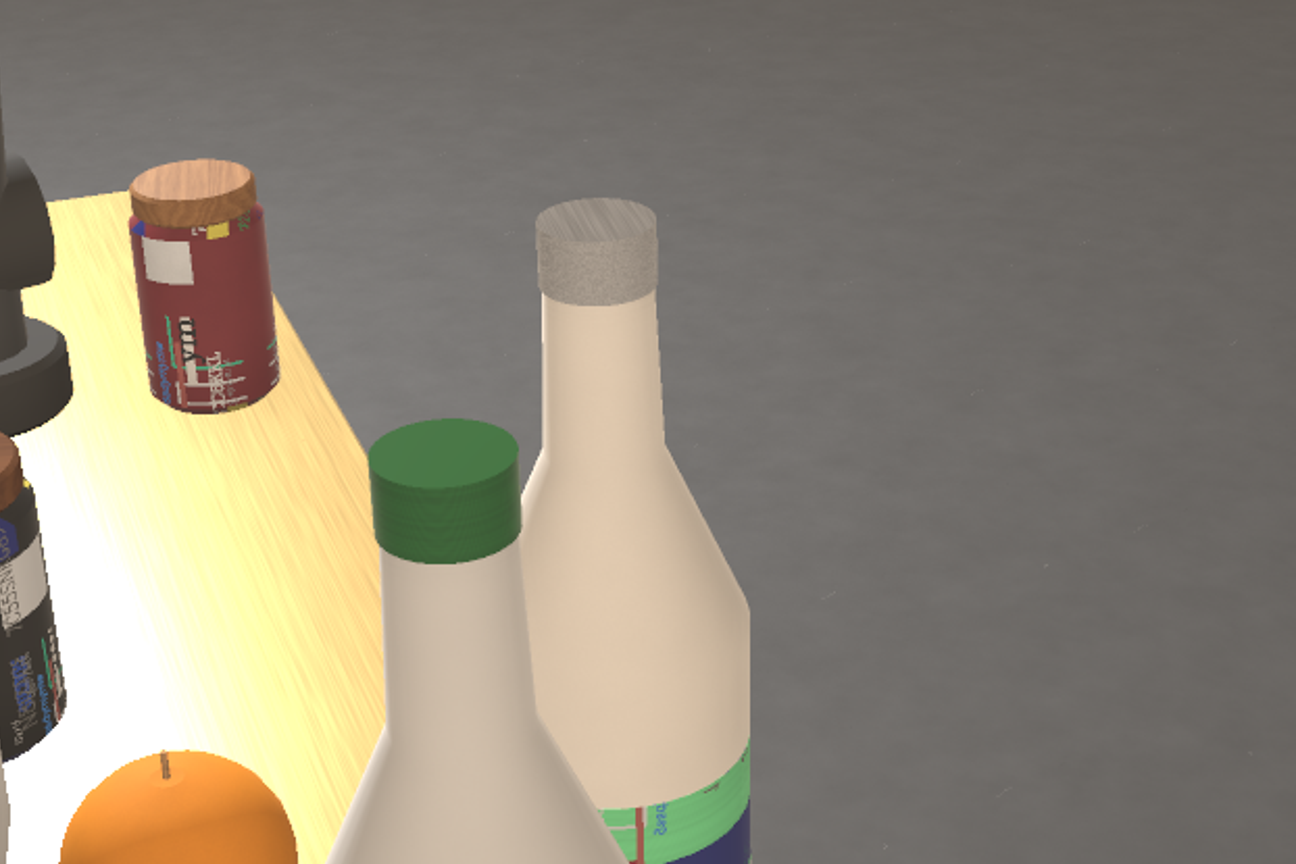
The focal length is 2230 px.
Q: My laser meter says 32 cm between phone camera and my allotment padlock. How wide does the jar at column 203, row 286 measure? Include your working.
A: Depth ≈ 112.1 cm
Edges: (139, 295), (269, 278)
Span in pixels = √((269 − 139)² + (295 − 278)²) = 131 px
Physical span = depth × span in pixels / focal length = 112.1 × 131 / 2230 = 6.6 cm
